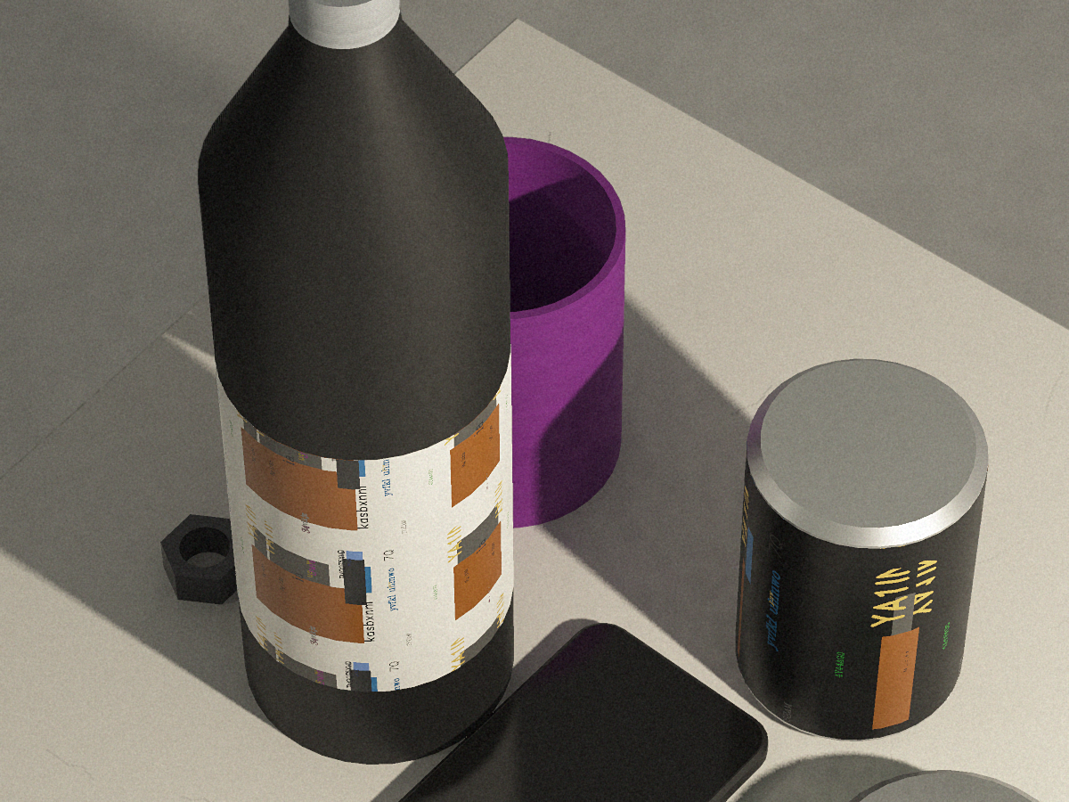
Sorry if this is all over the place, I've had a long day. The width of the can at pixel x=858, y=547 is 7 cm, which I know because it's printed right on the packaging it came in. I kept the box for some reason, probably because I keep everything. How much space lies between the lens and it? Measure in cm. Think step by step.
Real size ≈ 7.0 cm (your figure)
Edges: (741, 534), (974, 565)
Size in the image = √((974 - 741)² + (565 - 534)²) = 235 px
Focal length ≈ 4090 px
Distance = focal length · real size / size in the image = 4090 · 7.0 / 235 = 121.8 cm
